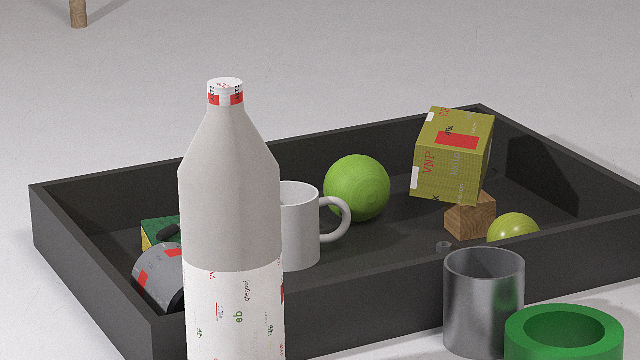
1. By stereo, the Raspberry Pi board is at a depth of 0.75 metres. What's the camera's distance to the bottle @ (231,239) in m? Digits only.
1.28
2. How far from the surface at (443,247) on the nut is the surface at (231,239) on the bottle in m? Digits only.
0.46
